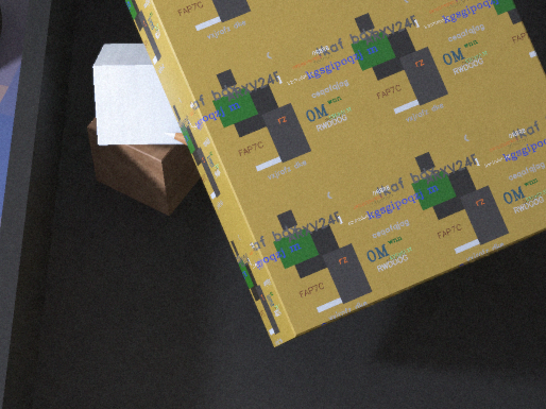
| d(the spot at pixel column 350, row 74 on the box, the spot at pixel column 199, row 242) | 0.16 m |
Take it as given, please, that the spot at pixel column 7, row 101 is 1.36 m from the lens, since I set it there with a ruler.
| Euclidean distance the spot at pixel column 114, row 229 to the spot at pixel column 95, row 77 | 0.09 m |
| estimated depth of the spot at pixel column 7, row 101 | 1.36 m |
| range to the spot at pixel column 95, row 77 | 1.25 m |
